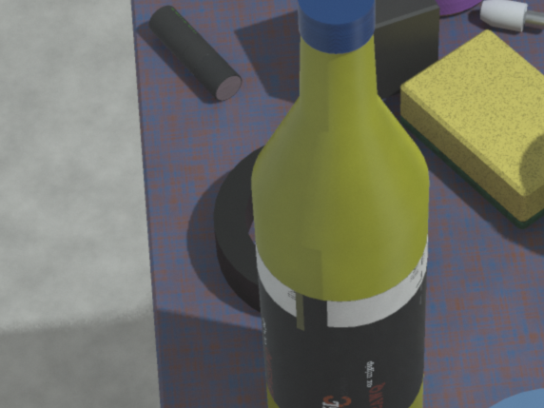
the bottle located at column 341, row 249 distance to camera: 36in
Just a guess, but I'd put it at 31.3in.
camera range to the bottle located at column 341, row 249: 36in
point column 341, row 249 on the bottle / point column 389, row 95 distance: 12in
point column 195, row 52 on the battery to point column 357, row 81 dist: 13.9in
